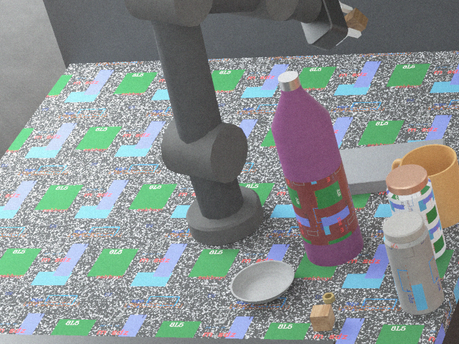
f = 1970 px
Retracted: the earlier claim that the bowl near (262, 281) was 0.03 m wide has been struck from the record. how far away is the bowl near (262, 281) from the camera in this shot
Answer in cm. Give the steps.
Real size ~ 9.7 cm
Opposite edges: (231, 292), (293, 271)
Size in pixels = sqrt((293 - 231)**2 + (292 - 271)**2) = 65 px
Depth = focal length * real size / size in pixels = 1970 * 9.7 / 65 = 294.0 cm
